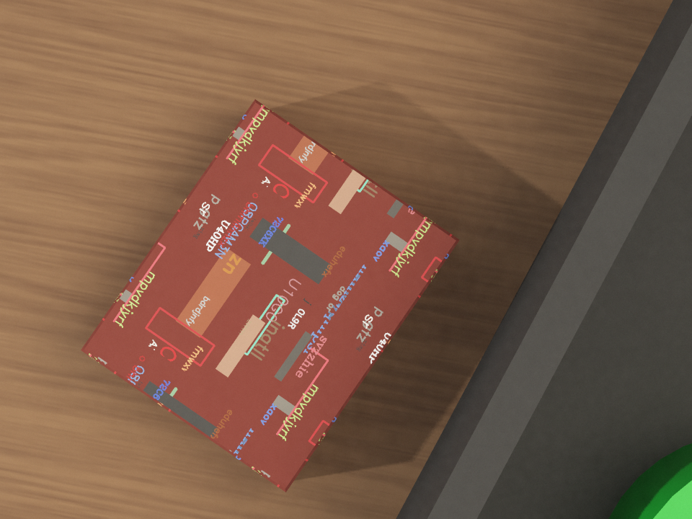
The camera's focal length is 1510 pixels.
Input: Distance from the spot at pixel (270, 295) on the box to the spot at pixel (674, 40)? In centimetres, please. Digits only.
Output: 13.7
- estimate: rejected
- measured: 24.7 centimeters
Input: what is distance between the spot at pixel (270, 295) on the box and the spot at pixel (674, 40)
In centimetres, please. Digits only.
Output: 24.7
